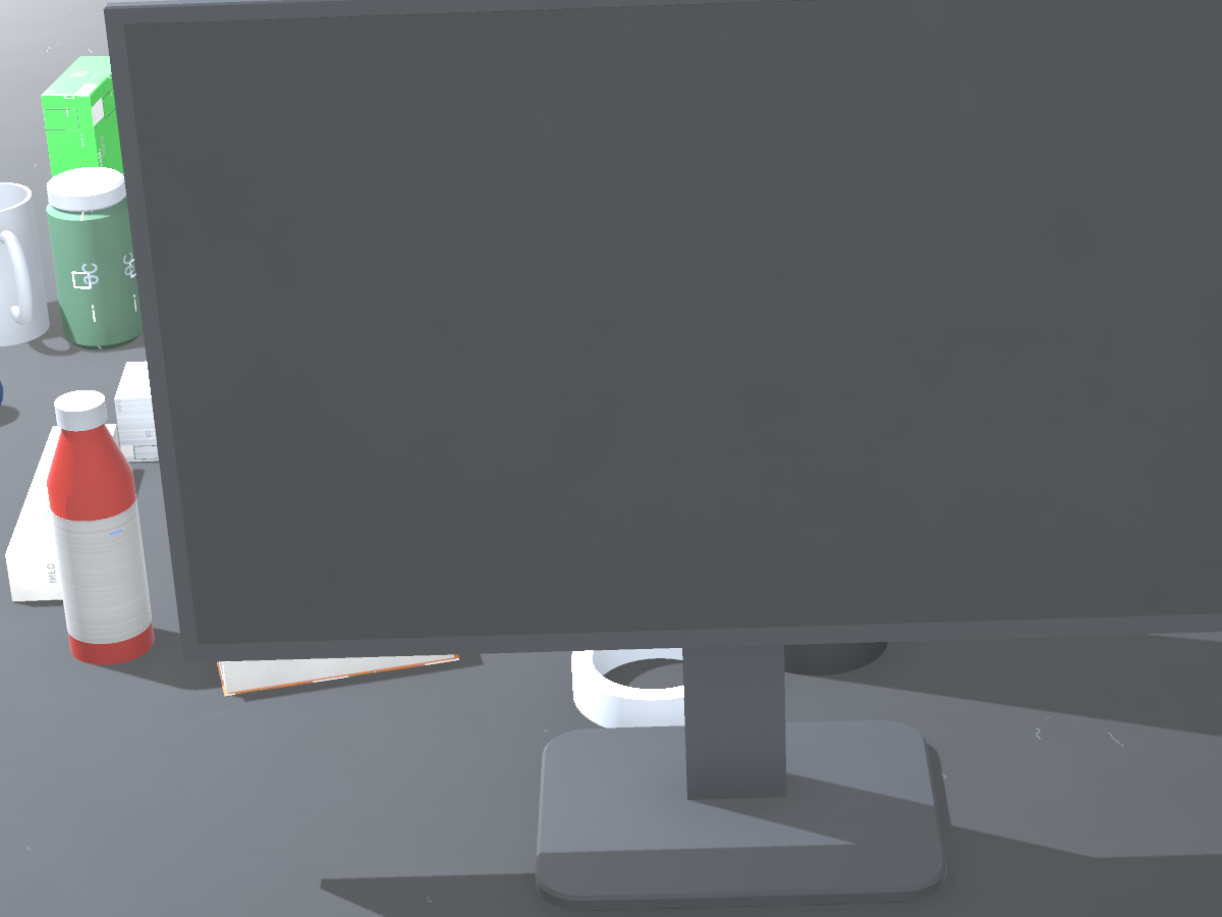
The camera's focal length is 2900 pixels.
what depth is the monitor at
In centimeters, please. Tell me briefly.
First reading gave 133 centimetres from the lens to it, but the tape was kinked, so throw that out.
Looks like 148 centimetres.
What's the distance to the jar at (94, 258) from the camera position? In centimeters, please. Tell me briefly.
I'd say 217 centimetres.
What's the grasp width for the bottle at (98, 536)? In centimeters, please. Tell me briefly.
I'd put it at 5 centimetres.
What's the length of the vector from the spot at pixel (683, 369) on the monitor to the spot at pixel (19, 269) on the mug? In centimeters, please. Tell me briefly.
85 centimetres or so.
